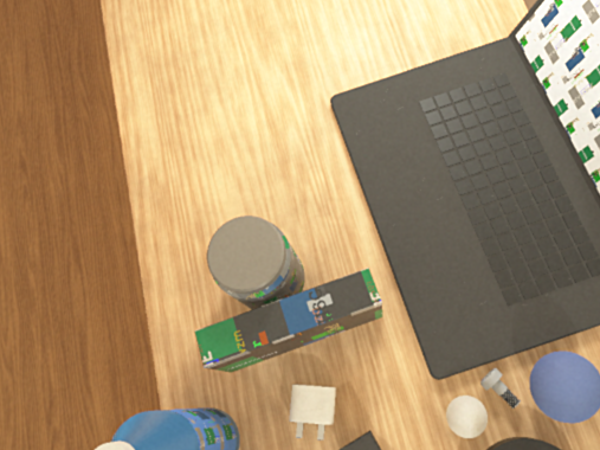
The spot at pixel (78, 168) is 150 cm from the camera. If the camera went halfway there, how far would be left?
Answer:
Going by the figure you gave, it's 75 cm.
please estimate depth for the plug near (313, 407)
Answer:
The depth is 56.8 cm.
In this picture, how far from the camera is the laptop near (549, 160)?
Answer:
62.4 cm.
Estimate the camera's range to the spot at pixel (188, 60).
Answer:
76.2 cm from the camera.
